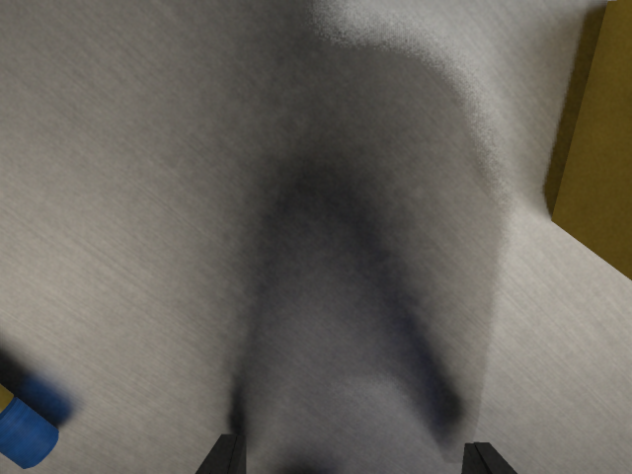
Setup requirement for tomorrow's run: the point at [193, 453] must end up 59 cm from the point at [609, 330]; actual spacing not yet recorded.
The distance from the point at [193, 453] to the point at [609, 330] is 9.9 cm.
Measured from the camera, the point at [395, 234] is 9.1 cm away.
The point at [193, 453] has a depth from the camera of 11.2 cm.
